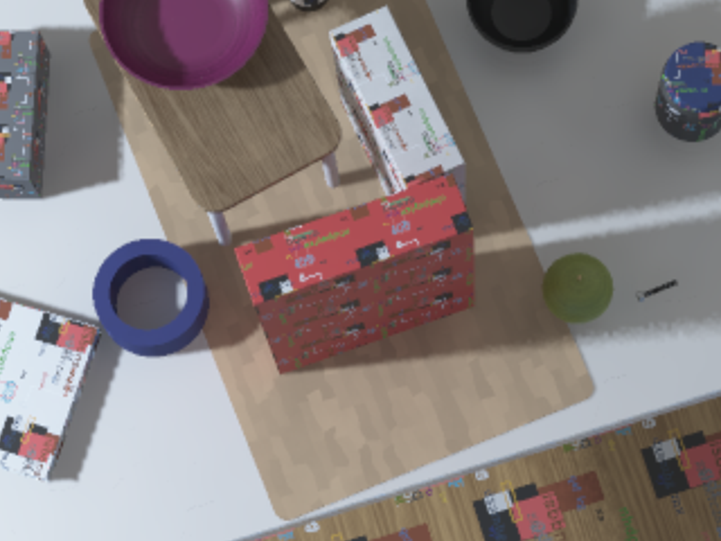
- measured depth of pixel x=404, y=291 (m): 2.2
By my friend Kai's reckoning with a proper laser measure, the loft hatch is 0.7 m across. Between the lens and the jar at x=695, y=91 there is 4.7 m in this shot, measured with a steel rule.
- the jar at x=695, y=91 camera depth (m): 4.7
